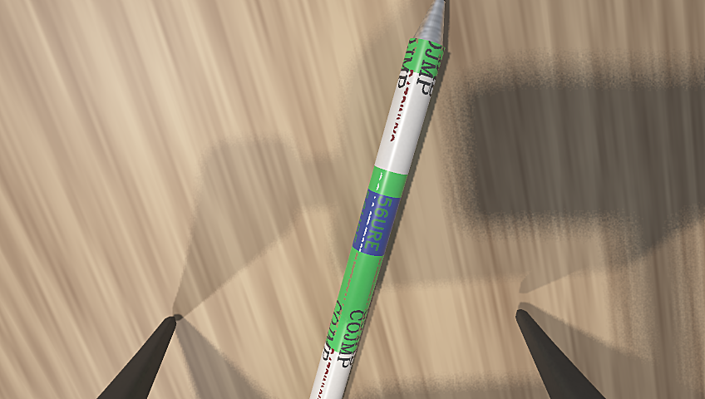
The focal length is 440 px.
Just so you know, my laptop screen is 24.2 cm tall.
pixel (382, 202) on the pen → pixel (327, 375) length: 5.2 cm
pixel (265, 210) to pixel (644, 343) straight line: 12.5 cm
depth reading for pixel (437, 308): 13.2 cm
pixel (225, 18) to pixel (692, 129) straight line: 13.1 cm
